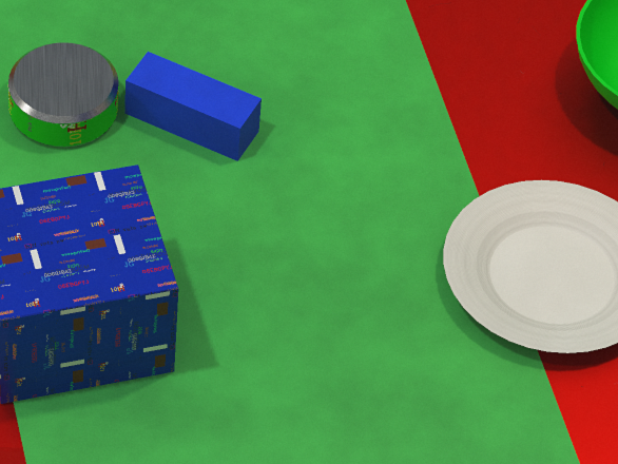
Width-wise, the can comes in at 0.08 m.
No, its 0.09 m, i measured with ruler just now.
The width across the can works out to 0.09 m.
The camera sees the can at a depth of 2.3 m.
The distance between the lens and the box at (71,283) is 2.08 m.
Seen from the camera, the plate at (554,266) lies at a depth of 2.23 m.
